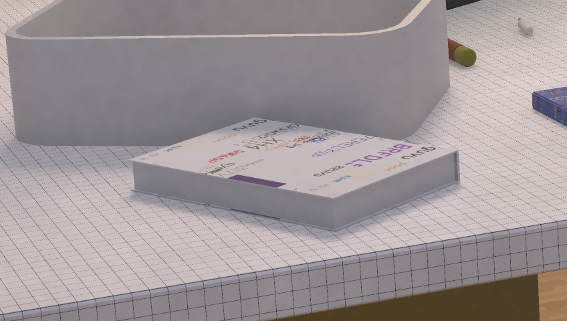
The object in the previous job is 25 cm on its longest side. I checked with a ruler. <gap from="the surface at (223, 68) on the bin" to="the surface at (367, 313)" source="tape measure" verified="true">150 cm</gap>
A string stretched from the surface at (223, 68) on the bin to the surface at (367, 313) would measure 150 cm.
